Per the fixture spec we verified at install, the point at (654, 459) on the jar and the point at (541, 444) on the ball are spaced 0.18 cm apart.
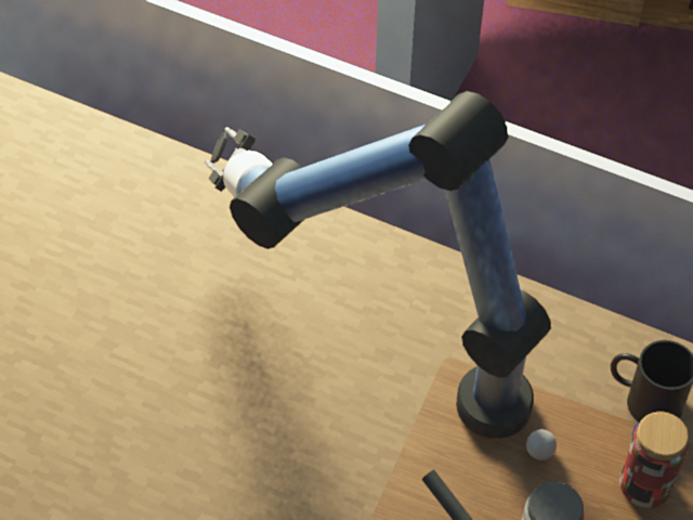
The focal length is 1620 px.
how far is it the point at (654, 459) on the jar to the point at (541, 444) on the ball That 0.18 cm doesn't fit this picture. I'd estimate 0.18 meters.
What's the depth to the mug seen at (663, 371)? 2.35 meters
